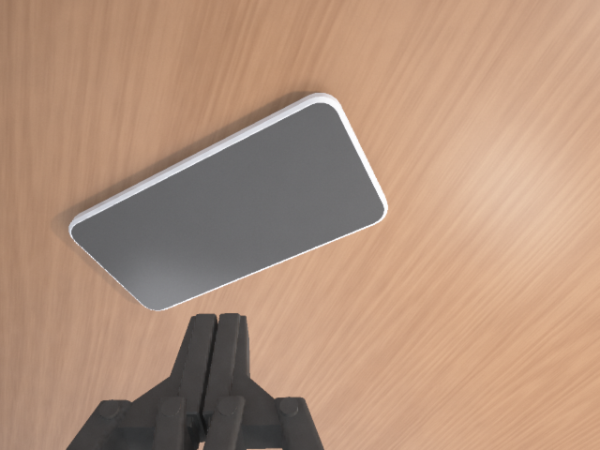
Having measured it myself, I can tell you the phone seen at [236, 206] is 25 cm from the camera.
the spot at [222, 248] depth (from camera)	26.8 cm
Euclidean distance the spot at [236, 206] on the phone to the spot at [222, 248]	3.3 cm
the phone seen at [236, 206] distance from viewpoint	25 cm
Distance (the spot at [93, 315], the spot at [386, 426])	27.7 cm
